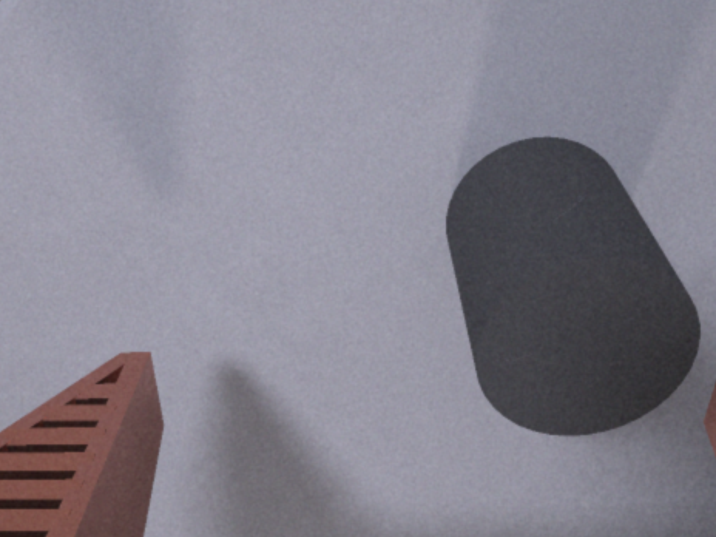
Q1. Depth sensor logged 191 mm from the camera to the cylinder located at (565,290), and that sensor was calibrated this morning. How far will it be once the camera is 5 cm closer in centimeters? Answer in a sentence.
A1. That would be 14.1 cm.

